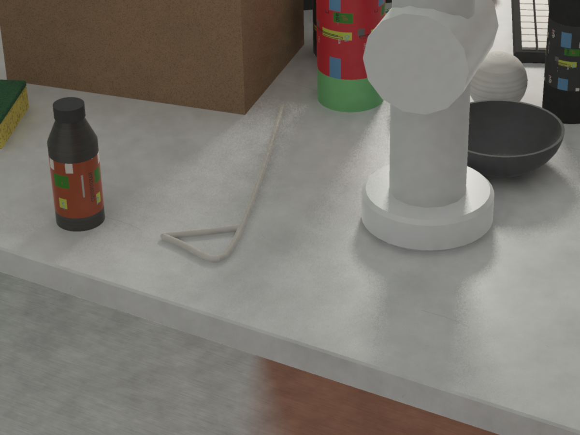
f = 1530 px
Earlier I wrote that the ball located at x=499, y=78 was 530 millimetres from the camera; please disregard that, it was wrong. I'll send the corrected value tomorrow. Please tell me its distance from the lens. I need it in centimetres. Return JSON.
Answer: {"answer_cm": 166}
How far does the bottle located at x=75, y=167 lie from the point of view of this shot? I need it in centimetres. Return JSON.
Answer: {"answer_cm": 146}
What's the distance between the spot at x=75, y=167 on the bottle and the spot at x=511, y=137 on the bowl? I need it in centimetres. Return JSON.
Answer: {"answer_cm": 47}
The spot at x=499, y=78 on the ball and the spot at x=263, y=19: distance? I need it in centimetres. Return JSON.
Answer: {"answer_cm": 27}
